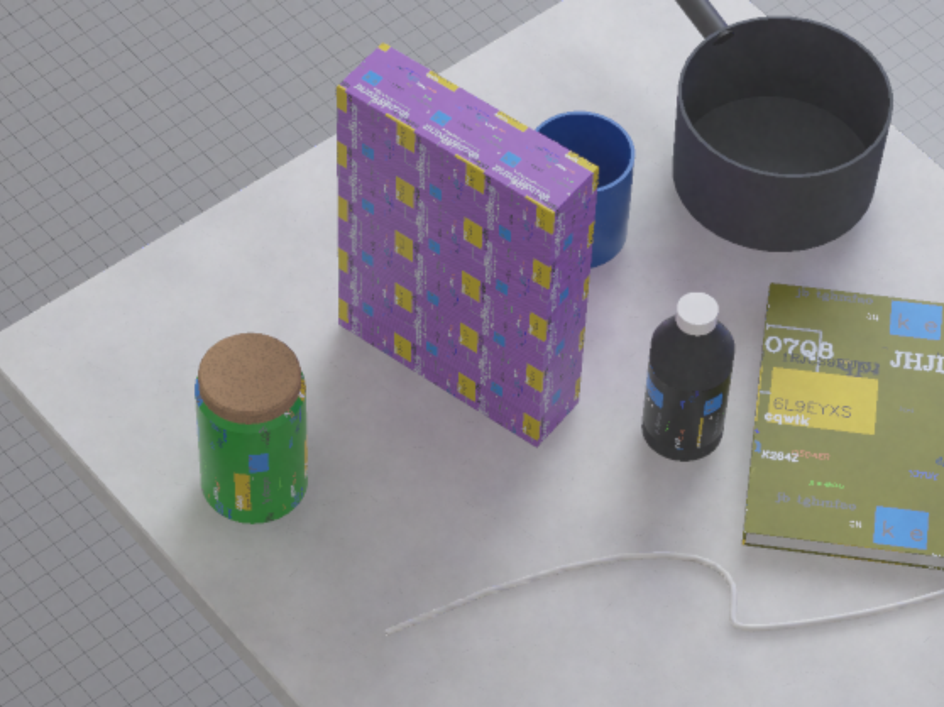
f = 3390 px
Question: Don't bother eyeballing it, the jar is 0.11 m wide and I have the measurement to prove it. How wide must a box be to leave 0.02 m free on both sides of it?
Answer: It works out to 0.15 m.

